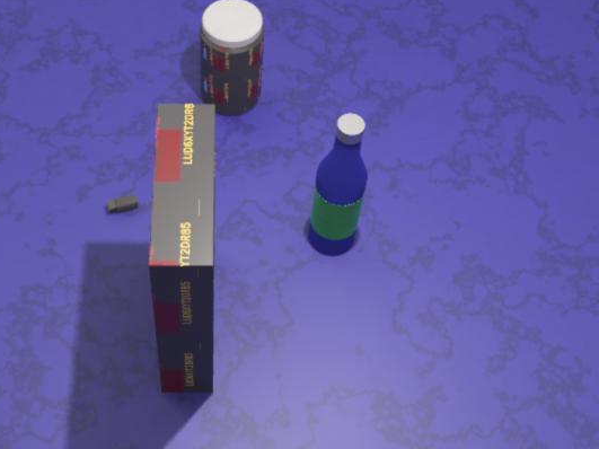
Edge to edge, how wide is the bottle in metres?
0.058 m
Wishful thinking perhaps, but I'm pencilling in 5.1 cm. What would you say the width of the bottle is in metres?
0.058 m
